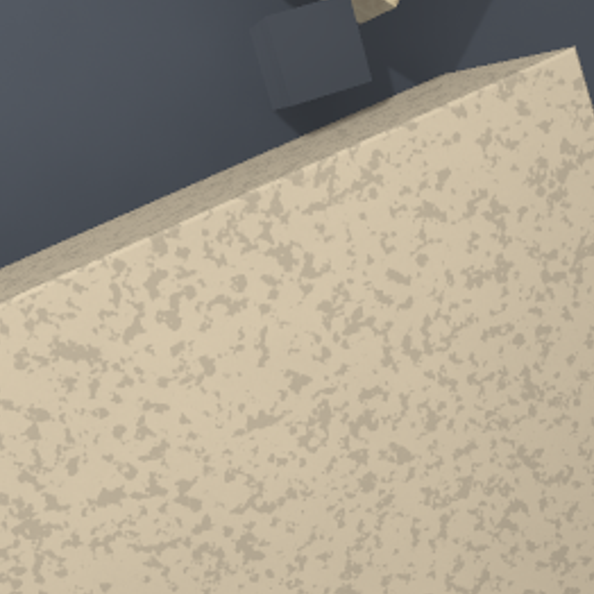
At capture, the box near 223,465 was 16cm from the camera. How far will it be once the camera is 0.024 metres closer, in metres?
0.136 metres.
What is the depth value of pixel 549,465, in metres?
About 0.179 metres.
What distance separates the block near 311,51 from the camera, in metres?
About 0.195 metres.
